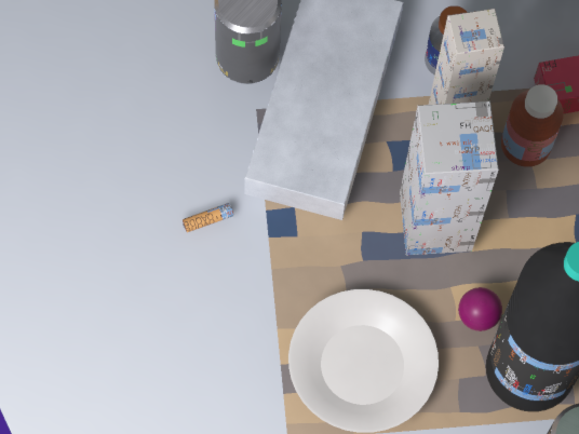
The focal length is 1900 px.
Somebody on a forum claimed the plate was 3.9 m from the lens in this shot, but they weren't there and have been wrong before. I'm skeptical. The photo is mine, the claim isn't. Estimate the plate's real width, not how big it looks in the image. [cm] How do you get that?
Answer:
Distance ≈ 183.8 cm
Endpoints: (288, 361), (438, 361)
Apparent size = 438 - 288 = 150 px
Physical size = distance * apparent size / focal length = 183.8 * 150 / 1900 = 14.5 cm
